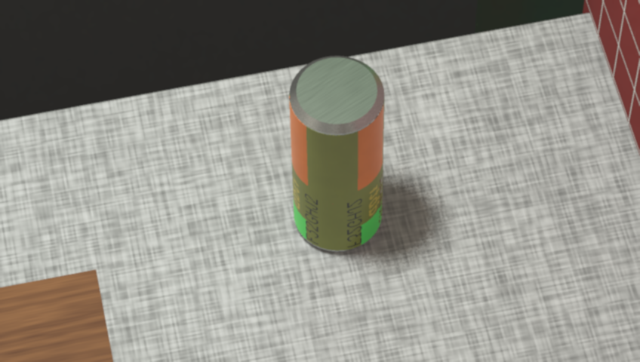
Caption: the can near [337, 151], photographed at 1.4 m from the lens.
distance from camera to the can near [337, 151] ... 1.4 m
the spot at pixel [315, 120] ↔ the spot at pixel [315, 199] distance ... 0.08 m
